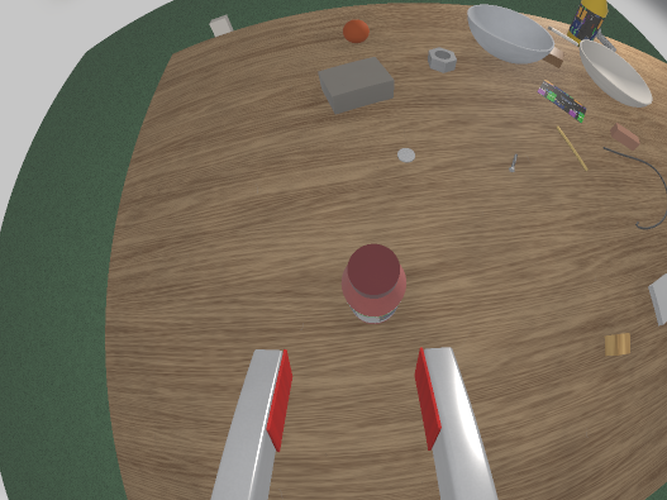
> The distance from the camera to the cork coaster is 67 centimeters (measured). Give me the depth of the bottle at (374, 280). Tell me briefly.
Depth: 16.3 centimeters.
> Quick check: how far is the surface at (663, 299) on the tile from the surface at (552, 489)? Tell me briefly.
Estimated: 28 centimeters.
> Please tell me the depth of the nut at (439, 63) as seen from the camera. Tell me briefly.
About 35.2 centimeters.
